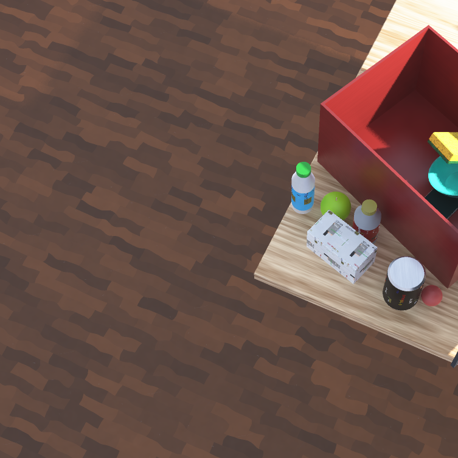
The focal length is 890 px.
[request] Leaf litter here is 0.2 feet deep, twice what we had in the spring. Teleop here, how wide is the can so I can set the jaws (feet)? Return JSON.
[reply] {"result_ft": 0.2}
